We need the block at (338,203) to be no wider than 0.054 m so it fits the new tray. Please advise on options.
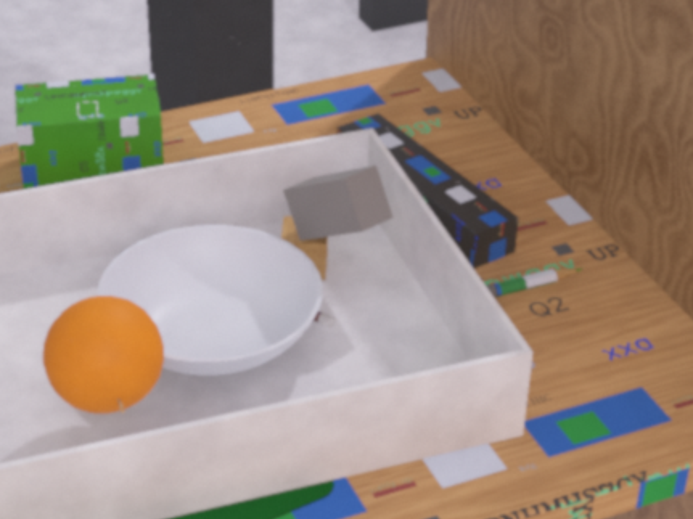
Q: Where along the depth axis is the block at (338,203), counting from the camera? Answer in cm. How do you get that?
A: Actual size ≈ 4.6 cm
Endpoints: (328, 174), (347, 233)
Apparent size = √((347 − 328)² + (233 − 174)²) = 62 px
Focal length ≈ 1590 px
Depth = focal length × actual size / apparent size = 1590 × 4.6 / 62 = 118.0 cm
